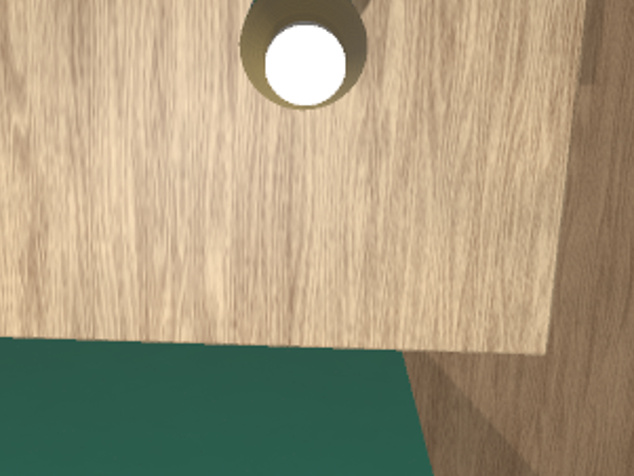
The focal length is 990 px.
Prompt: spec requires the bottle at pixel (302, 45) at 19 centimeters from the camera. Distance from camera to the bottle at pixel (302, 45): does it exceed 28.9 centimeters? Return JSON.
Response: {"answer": true}

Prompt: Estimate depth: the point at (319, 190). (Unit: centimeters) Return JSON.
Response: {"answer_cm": 56}

